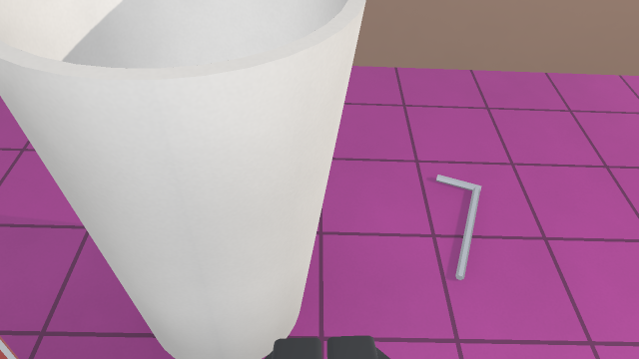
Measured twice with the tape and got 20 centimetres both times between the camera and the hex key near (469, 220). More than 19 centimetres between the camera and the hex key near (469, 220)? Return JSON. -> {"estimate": true}
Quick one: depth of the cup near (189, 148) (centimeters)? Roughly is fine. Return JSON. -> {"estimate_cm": 8}
